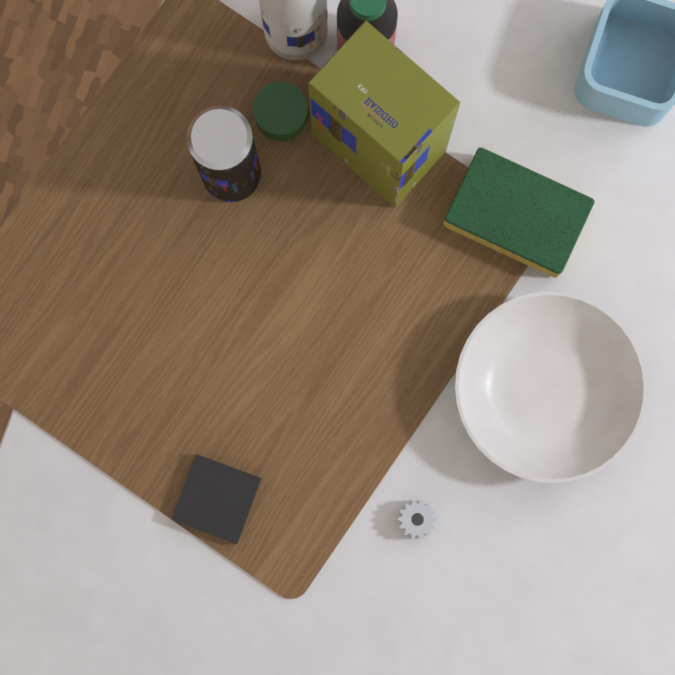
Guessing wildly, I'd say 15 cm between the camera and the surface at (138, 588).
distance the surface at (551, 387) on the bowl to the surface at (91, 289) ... 41 cm
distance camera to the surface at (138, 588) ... 125 cm
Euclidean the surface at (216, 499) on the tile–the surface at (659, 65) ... 55 cm
